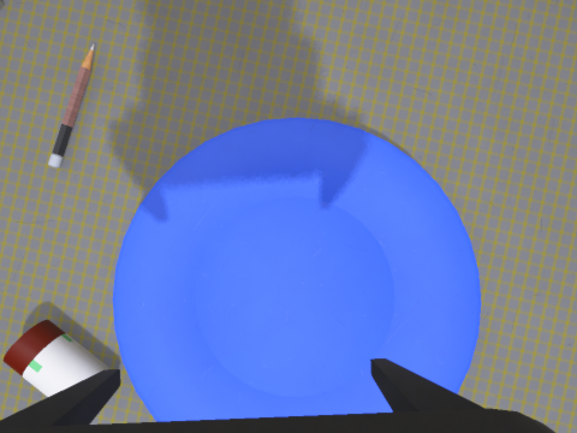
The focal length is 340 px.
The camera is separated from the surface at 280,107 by 24.5 cm.
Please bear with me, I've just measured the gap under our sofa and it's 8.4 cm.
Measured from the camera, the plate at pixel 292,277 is 24 cm away.
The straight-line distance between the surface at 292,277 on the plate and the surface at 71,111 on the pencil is 19.3 cm.
